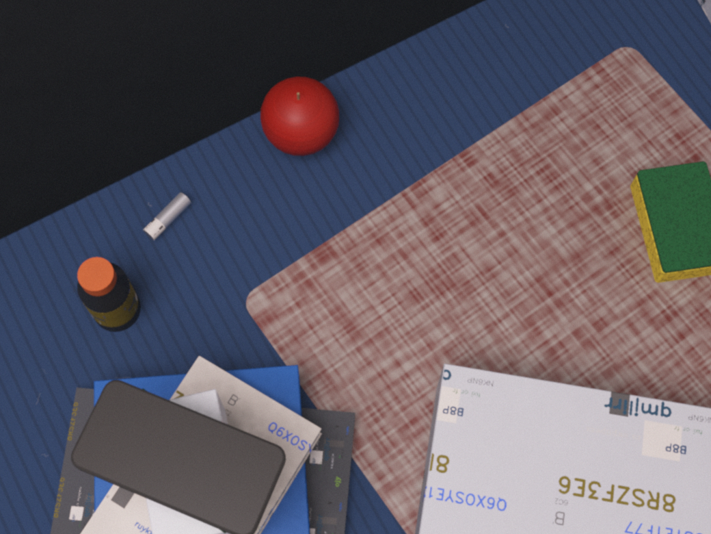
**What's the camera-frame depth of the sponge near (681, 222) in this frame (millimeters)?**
1032 millimeters

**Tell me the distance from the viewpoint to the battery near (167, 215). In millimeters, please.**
1051 millimeters

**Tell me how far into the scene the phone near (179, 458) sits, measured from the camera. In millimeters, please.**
797 millimeters

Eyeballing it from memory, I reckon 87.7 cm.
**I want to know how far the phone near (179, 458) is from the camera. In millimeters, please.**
797 millimeters

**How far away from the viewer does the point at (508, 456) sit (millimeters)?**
908 millimeters

